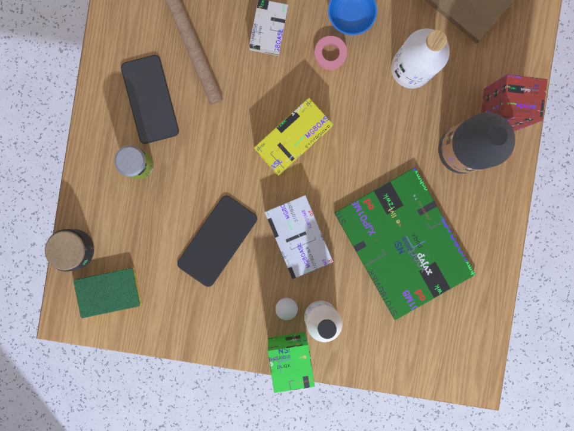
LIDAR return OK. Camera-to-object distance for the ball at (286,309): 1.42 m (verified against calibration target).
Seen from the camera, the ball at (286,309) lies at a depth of 1.42 m.
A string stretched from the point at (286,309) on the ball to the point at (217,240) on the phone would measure 0.13 m.
